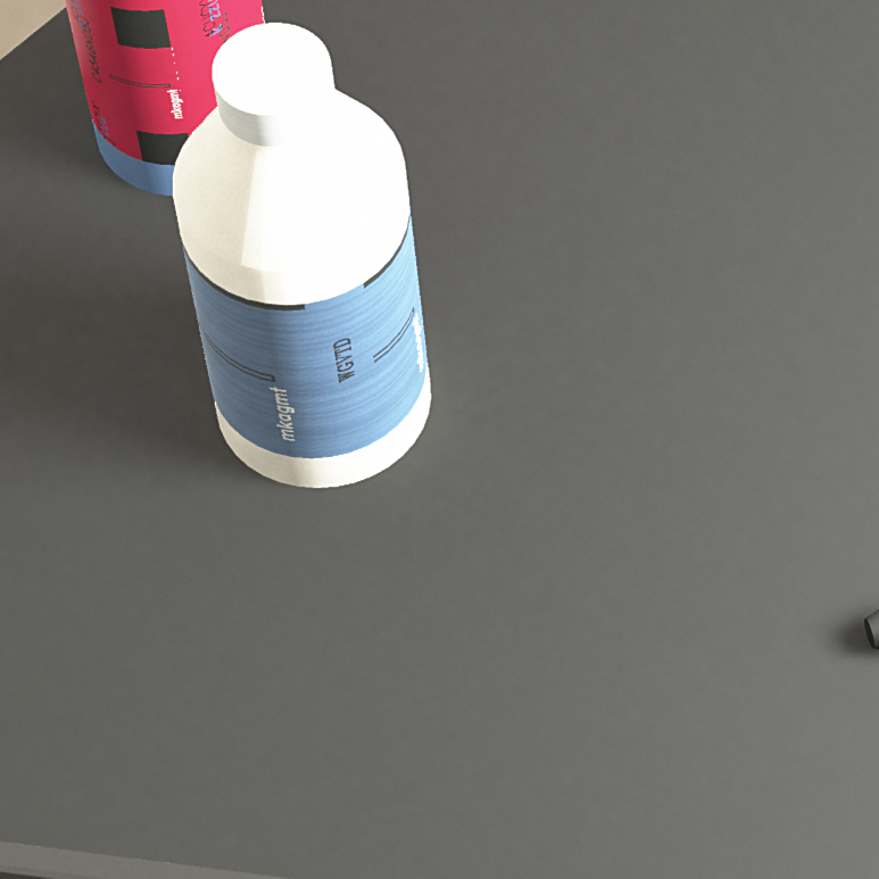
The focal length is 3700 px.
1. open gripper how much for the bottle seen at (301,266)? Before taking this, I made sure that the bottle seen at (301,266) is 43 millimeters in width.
43 millimeters.
